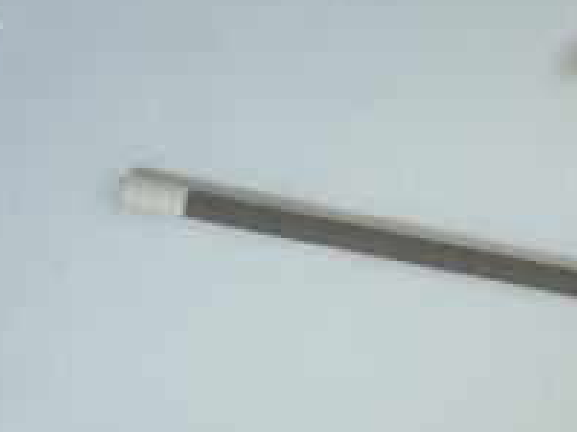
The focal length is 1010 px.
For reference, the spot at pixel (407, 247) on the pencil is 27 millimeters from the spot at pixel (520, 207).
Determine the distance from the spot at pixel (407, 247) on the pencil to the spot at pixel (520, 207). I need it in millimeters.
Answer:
The stated value is 27 millimeters.
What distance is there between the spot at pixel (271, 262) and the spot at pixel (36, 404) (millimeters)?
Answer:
I get 76 millimeters.
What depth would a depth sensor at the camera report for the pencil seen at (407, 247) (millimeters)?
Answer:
Depth: 224 millimeters.
